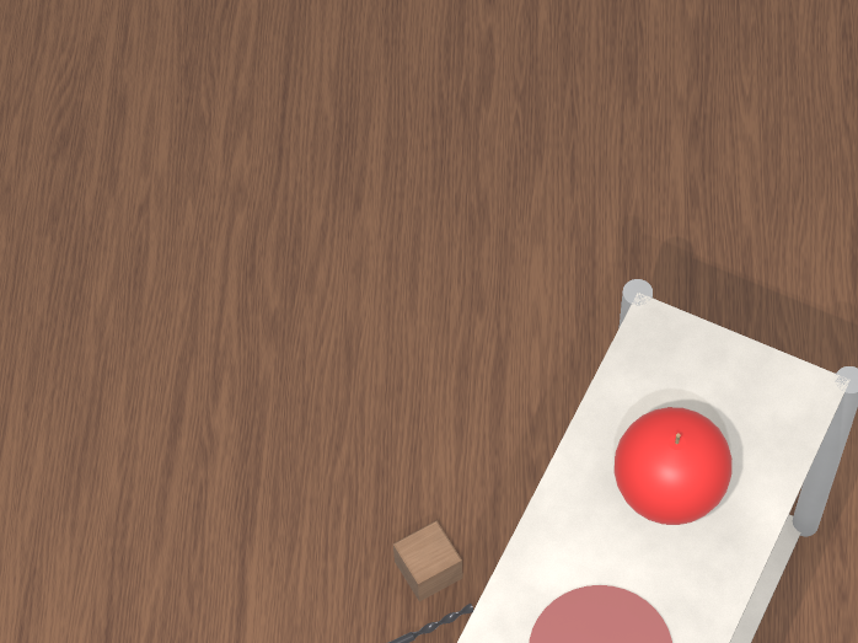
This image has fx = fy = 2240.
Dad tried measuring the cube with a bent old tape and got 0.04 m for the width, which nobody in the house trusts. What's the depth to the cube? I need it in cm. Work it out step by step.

True size: about 4.2 cm
Endpoints: (403, 574), (452, 547)
Apparent size = sqrt((452 - 403)^2 + (574 - 547)^2) = 56 px
Depth = focal length * true size / apparent size = 2240 * 4.2 / 56 = 168.0 cm
